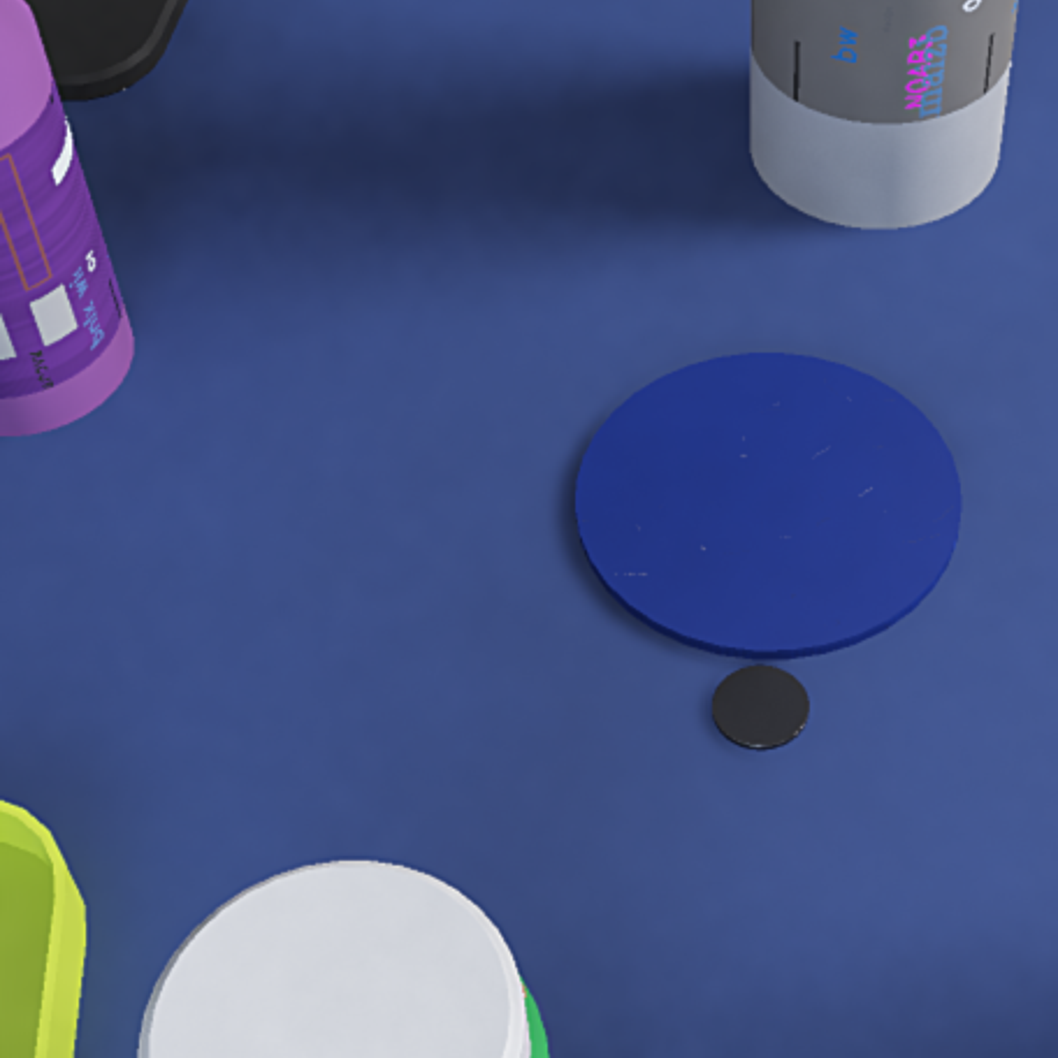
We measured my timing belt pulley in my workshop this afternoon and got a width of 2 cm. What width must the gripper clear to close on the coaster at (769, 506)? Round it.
10 cm
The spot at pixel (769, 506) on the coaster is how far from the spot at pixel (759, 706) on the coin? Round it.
6 cm
